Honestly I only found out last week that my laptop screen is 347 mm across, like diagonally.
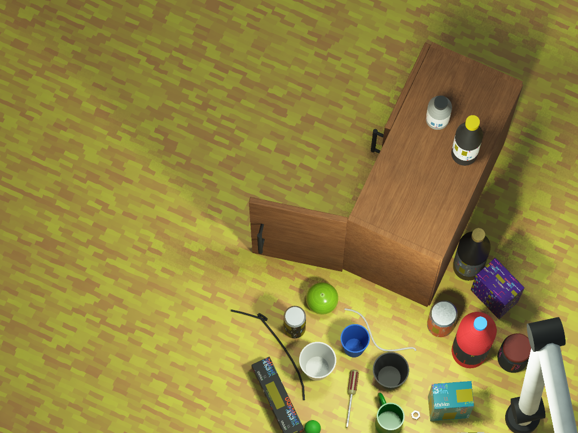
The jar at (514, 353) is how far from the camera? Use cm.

~505 cm

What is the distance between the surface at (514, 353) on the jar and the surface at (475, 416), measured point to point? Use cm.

~20 cm

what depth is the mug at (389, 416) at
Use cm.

~514 cm

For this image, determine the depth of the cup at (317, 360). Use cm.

~517 cm

